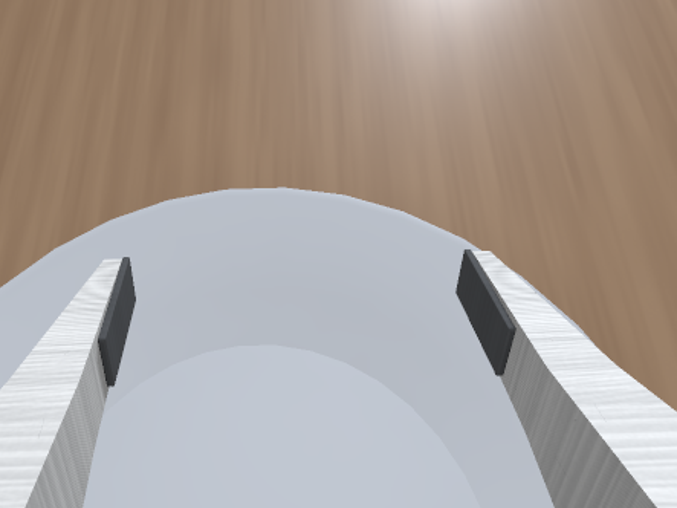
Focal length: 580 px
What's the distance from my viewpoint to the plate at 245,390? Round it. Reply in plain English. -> I'd estimate 20cm.
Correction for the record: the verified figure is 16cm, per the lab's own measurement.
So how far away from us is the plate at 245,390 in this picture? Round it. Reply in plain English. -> The depth is 16cm.
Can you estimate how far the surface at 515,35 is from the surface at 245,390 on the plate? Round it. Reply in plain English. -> I get 16cm.
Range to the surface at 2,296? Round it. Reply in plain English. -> Depth: 15cm.
